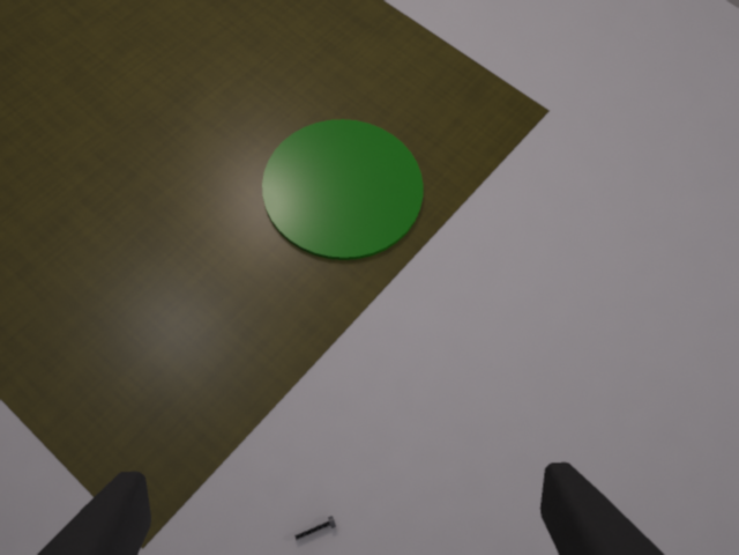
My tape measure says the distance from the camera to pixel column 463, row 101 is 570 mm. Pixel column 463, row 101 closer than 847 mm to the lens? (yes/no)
yes
